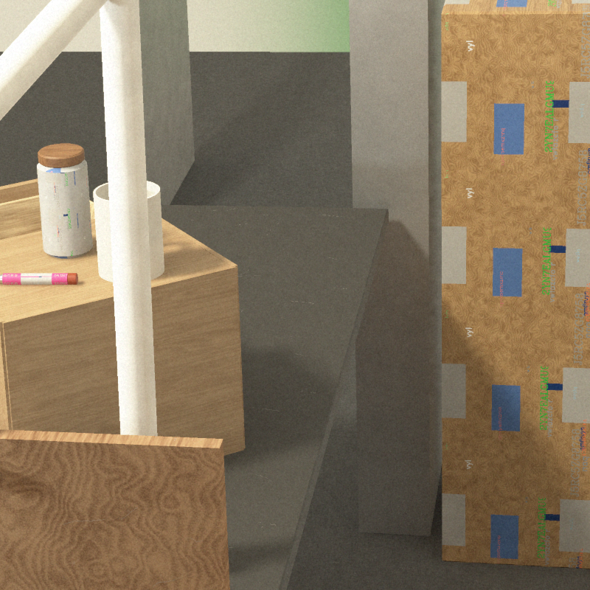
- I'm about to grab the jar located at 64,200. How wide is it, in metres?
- around 0.07m
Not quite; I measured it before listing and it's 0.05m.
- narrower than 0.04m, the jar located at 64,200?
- no
